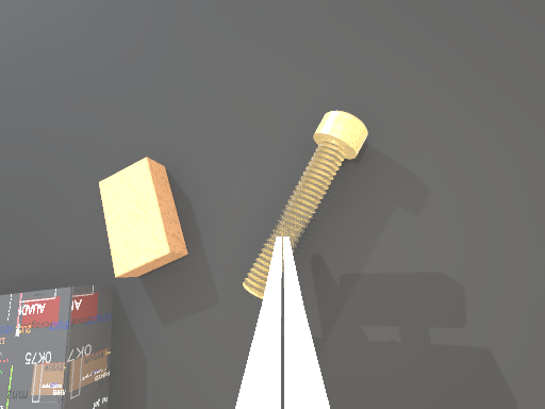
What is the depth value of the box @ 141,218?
198 mm
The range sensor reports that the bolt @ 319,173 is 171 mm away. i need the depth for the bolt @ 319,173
171 mm
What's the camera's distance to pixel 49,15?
331 mm
